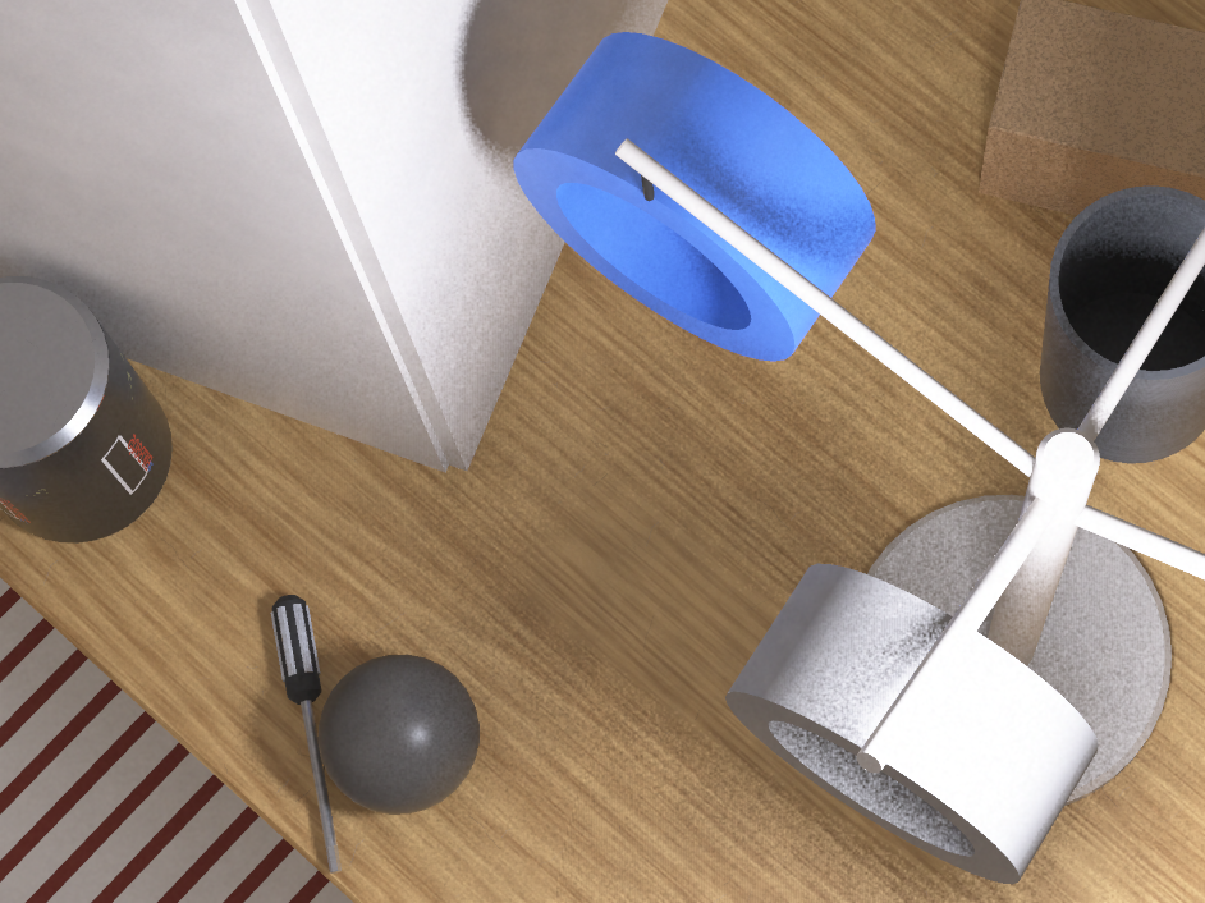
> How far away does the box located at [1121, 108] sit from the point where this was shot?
I'd estimate 105.1 cm.
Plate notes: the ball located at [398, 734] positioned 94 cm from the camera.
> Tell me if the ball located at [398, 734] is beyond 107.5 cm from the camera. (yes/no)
no
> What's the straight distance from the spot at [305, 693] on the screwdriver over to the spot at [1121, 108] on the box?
It comes to 37.5 cm.
